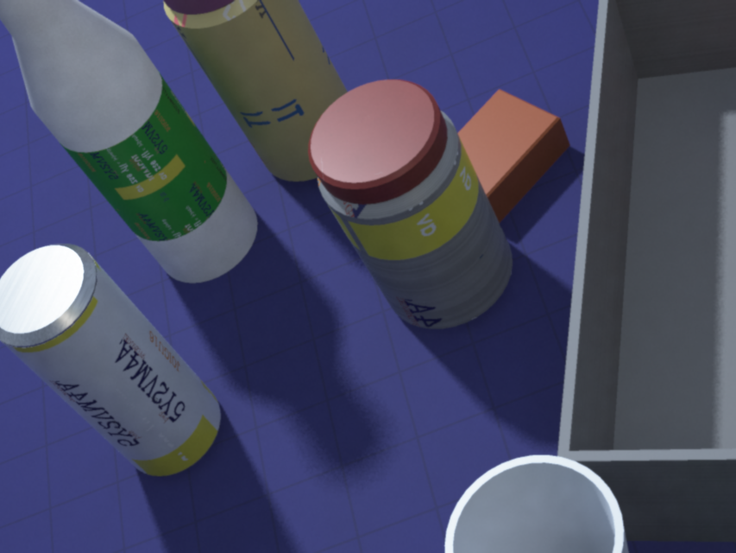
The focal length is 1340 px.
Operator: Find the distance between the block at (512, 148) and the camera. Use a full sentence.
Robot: The distance between the lens and the block at (512, 148) is 0.677m.
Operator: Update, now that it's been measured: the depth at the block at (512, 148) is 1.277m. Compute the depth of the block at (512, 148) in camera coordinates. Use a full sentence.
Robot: The depth of the block at (512, 148) is 1.277m.
